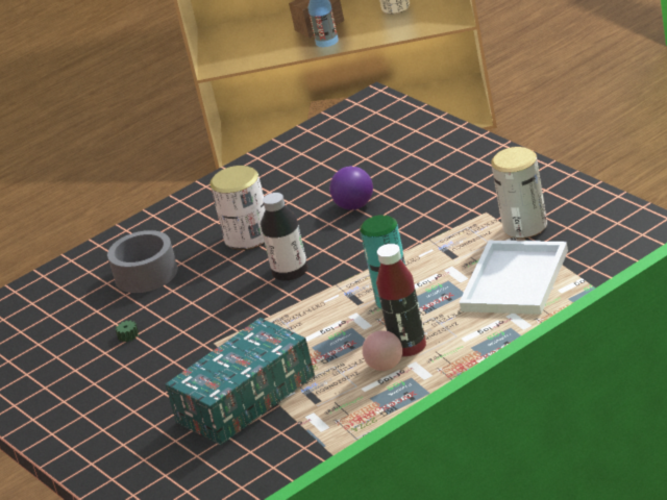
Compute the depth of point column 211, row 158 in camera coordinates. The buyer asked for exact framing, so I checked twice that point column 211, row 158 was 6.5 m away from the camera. 6.5 m
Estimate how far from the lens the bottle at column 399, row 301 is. 3.83 m
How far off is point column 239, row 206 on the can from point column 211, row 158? 2.28 m
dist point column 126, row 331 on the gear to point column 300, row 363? 0.4 m
